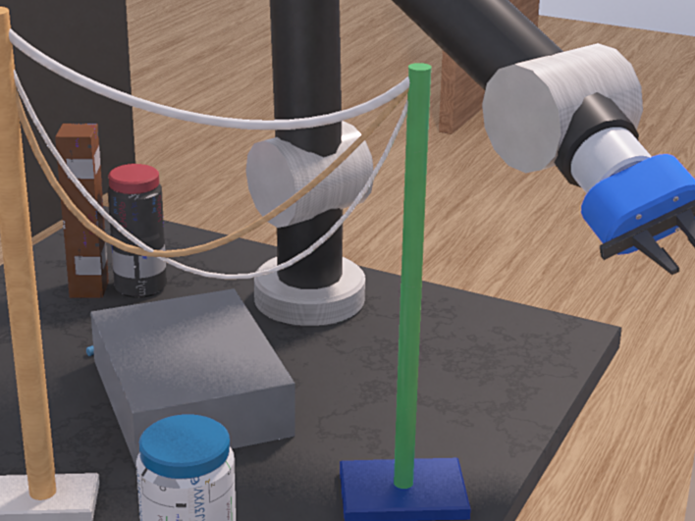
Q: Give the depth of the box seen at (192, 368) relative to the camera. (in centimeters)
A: 124.9
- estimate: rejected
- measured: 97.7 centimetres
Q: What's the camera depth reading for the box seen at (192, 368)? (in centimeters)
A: 97.7
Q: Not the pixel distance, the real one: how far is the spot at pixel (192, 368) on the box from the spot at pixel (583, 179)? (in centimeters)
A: 32.8
